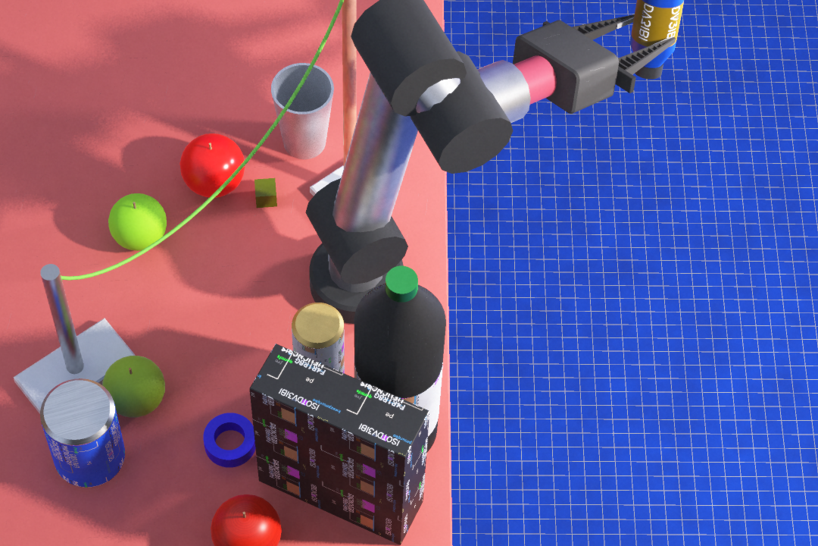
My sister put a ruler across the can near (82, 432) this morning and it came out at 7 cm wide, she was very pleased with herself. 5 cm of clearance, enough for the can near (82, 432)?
nope
